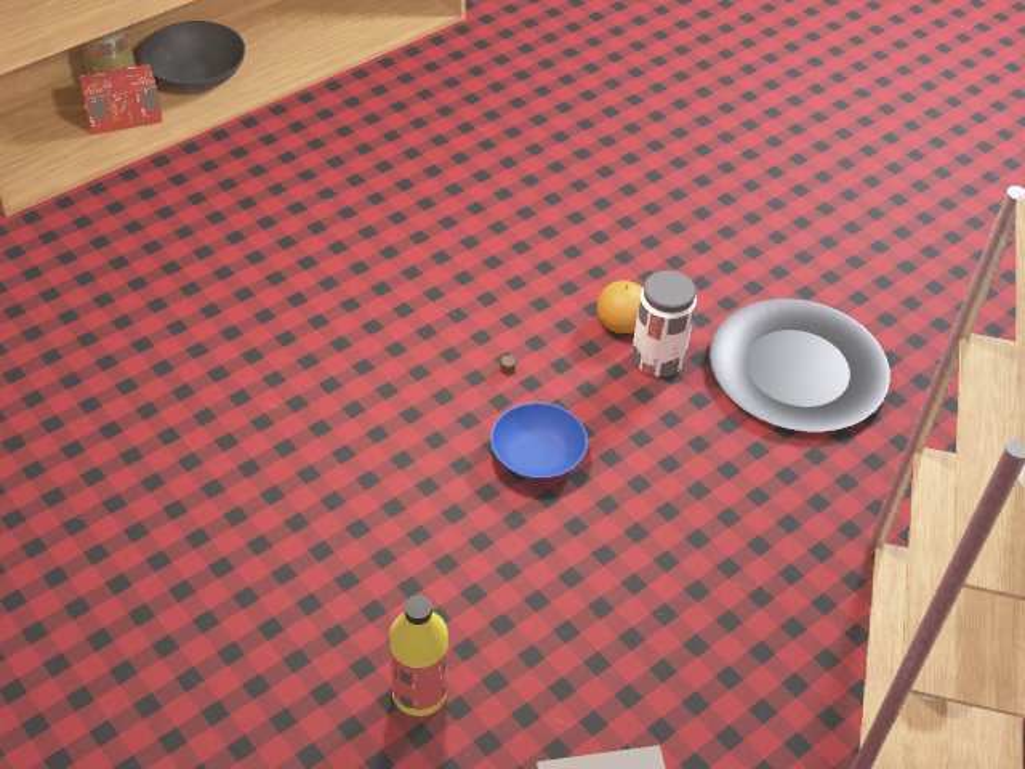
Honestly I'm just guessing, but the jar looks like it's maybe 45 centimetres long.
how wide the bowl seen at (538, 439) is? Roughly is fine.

about 13 centimetres

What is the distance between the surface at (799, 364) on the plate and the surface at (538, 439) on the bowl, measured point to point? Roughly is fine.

about 41 centimetres

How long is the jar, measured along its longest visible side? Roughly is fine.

about 15 centimetres

